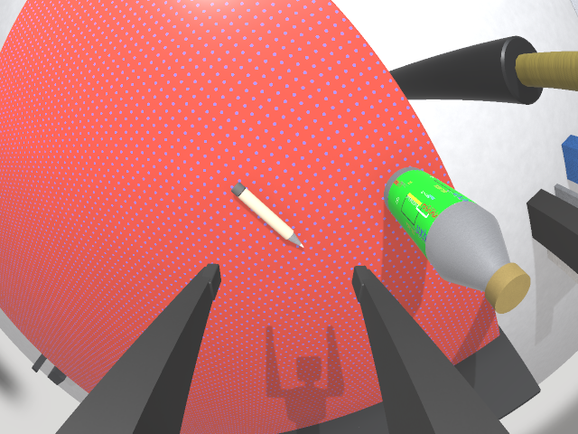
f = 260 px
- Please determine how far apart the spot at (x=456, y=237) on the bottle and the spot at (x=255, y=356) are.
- 38 cm
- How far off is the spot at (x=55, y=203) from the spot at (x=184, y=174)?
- 25.3 cm
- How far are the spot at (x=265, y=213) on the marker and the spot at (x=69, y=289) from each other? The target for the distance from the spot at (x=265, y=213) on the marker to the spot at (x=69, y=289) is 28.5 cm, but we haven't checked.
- 43.7 cm
